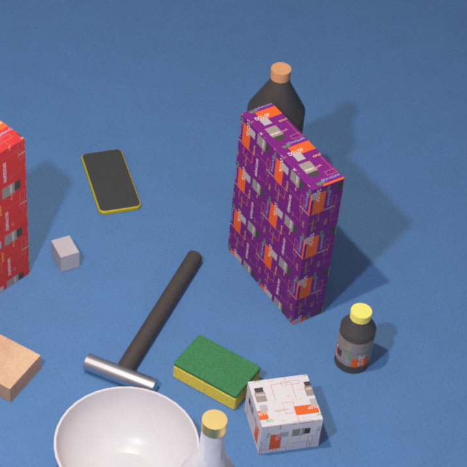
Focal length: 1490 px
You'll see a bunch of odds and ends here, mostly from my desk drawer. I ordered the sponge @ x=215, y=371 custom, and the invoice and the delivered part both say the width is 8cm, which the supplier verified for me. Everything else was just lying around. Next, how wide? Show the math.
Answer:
Real size ≈ 8.0 cm, as given
So the width is 8.0 cm.
